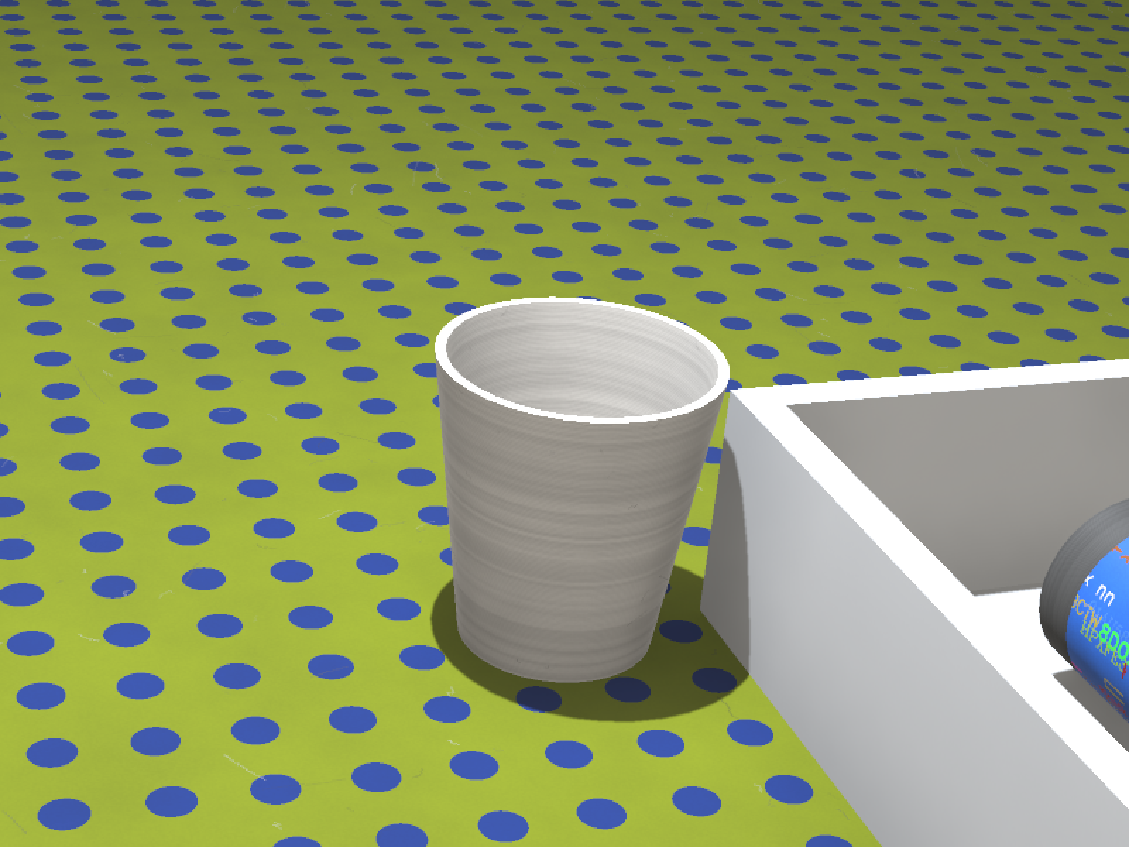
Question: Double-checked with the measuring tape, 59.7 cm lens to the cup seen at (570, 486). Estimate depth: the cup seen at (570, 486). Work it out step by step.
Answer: Depth ~ 59.7 cm (given)
Answer: 59.7 cm
